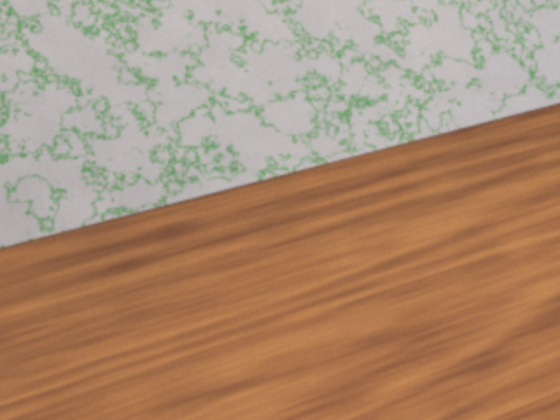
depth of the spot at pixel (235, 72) Approximately 58.2 inches.
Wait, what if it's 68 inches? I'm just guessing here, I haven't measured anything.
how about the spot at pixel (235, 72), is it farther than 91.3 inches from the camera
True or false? False
